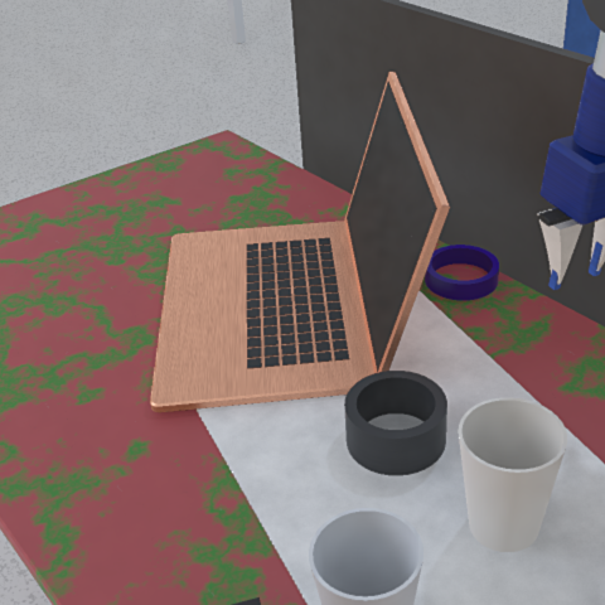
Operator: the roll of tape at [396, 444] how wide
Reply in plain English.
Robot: My estimate is 93 mm.
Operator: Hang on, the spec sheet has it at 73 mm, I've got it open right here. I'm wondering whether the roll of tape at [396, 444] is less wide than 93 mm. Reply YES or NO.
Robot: YES
